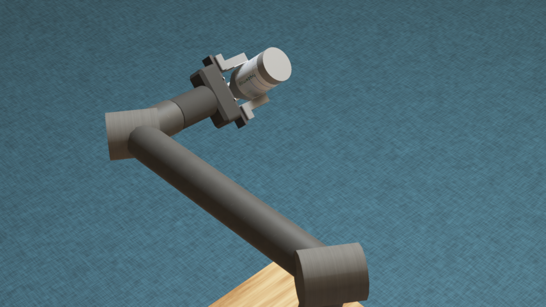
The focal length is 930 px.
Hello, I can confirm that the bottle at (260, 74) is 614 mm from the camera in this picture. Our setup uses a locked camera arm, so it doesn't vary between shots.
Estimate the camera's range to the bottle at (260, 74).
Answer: 614 mm
